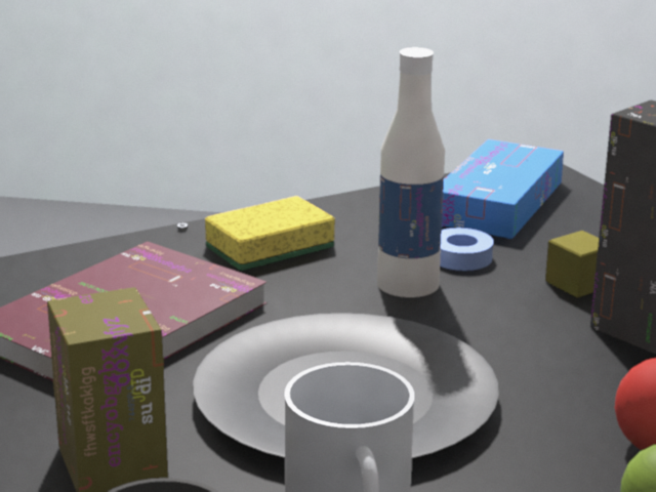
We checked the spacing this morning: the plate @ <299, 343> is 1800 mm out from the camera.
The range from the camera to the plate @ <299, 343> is 1800 mm.
